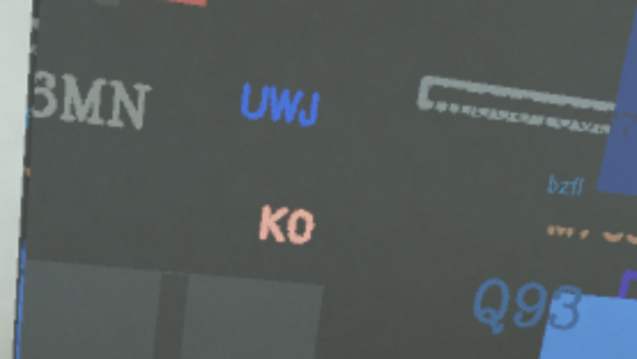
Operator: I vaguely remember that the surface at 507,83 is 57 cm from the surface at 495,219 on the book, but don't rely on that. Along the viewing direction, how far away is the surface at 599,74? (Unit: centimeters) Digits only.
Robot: 10.5
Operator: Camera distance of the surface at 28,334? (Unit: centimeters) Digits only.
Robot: 9.7
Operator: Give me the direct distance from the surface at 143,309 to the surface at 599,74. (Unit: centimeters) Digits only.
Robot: 6.7
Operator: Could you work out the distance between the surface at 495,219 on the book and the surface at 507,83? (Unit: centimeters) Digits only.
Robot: 1.8
